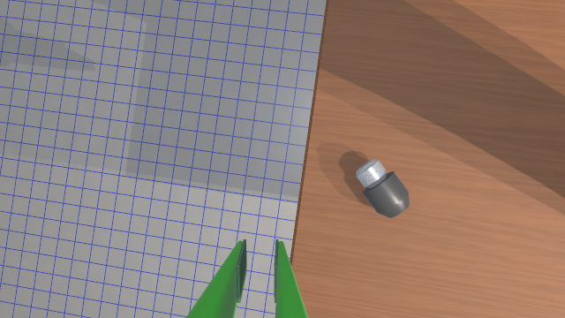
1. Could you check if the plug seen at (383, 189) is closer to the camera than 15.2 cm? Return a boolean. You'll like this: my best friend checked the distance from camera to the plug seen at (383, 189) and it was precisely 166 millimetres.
false
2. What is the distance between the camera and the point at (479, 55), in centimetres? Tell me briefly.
Depth: 18.2 cm.
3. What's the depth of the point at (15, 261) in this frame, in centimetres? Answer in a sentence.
That's 75.7 cm.
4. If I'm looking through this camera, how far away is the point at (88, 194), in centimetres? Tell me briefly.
74.7 cm.
